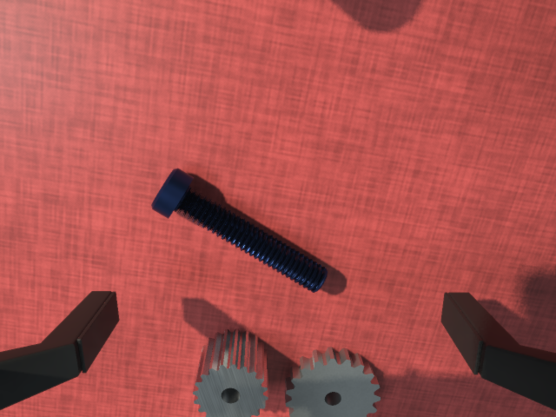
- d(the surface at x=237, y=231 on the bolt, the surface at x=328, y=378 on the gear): 2.7 inches
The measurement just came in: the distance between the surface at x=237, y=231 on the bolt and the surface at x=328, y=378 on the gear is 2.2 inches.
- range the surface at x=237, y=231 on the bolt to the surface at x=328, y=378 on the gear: 2.2 inches
